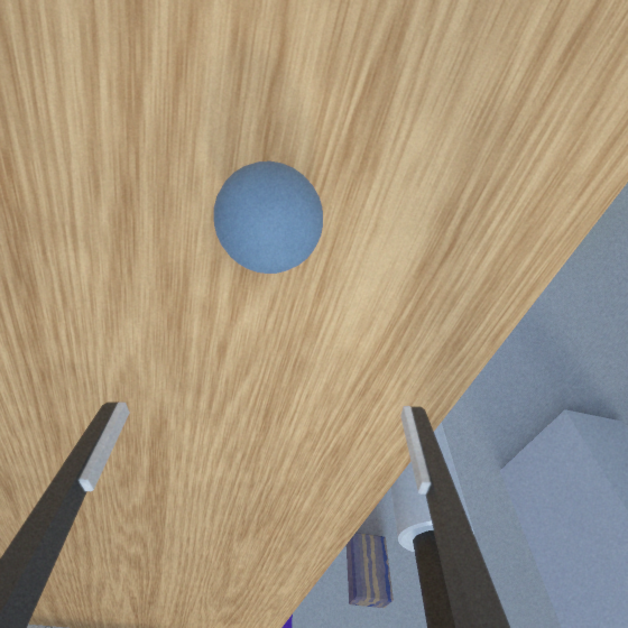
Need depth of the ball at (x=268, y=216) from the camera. 6.9 inches
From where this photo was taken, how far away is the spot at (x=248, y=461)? 15.6 inches
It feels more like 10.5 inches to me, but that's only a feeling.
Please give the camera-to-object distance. 15.6 inches
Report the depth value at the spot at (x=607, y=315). 40.6 inches
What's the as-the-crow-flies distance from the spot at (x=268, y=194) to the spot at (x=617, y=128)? 7.2 inches
